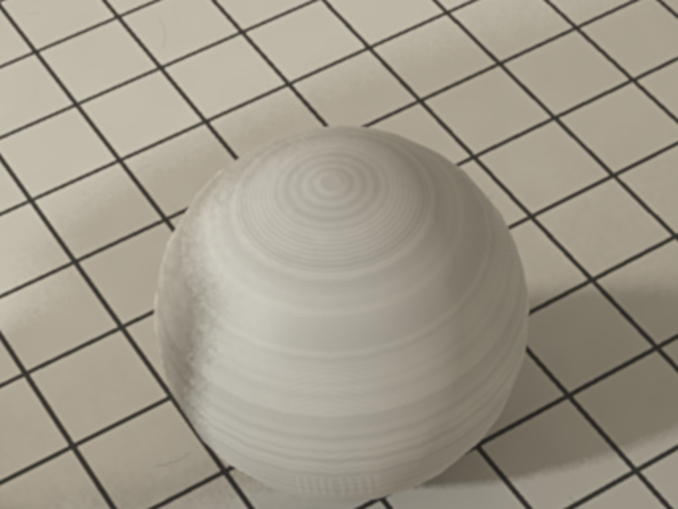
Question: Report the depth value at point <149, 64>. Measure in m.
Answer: 0.44 metres

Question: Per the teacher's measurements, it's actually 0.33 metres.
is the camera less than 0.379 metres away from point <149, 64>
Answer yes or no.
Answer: Yes

